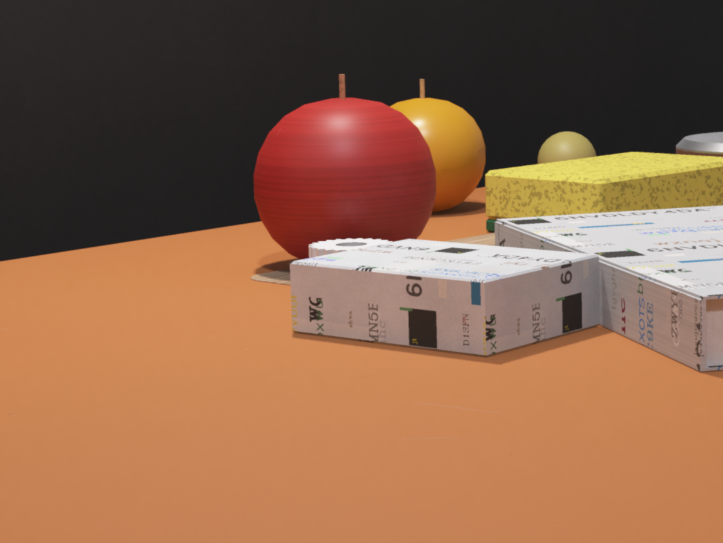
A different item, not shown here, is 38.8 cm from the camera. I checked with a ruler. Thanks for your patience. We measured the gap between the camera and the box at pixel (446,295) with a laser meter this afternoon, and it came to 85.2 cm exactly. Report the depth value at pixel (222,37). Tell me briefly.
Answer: In camera coordinates, pixel (222,37) has a depth of 159.7 cm.
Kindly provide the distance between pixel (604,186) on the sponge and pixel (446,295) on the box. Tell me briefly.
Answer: Between pixel (604,186) on the sponge and pixel (446,295) on the box, the distance is 34.2 cm.
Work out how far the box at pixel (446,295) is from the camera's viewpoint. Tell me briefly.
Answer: The box at pixel (446,295) has a depth from the camera of 85.2 cm.
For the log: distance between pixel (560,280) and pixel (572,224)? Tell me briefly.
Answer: The 3D distance between pixel (560,280) and pixel (572,224) comes to 15.1 cm.
